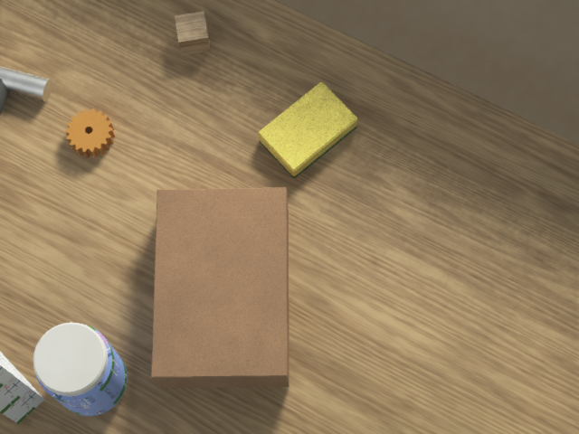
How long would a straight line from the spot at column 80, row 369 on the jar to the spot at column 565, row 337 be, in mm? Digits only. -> 515
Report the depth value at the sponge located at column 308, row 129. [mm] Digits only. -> 1353
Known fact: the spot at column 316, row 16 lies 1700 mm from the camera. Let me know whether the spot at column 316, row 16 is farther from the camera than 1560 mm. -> Yes
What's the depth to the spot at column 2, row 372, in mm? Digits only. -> 1134
